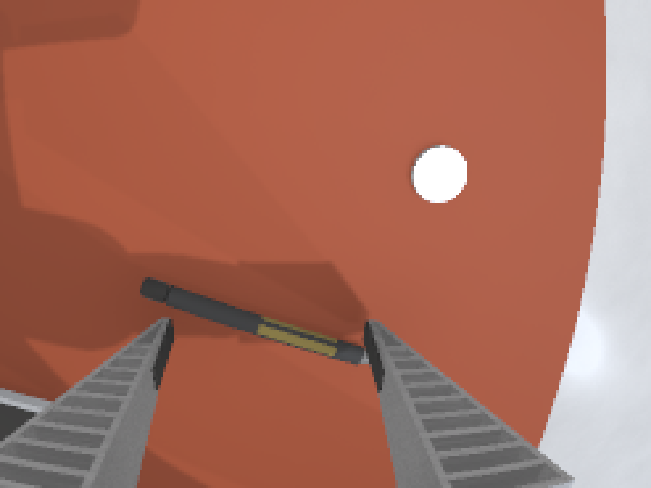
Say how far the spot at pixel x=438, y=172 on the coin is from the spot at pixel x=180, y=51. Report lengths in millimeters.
About 86 millimeters

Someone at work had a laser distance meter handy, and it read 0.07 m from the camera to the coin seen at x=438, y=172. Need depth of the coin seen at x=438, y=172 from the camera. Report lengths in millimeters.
70 millimeters

